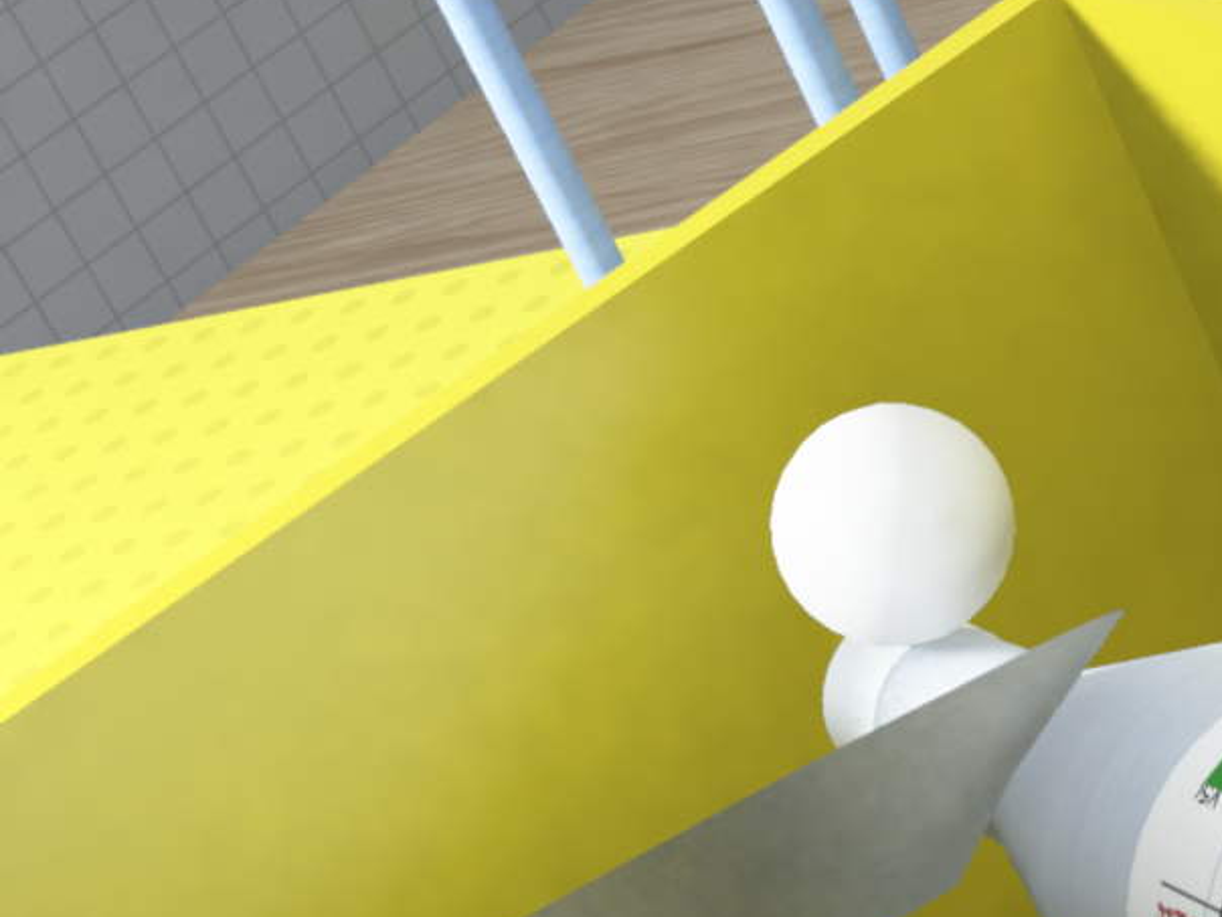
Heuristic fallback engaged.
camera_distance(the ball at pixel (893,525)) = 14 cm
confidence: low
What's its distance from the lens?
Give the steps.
Actual span: about 3.9 cm
Endpoints: (808, 439), (979, 610)
Span in pixels = sqrt((979 - 808)^2 + (610 - 439)^2) = 242 px
Focal length: about 3970 px
Distance = focal length * actual span / span in pixels = 3970 * 3.9 / 242 = 64.0 cm
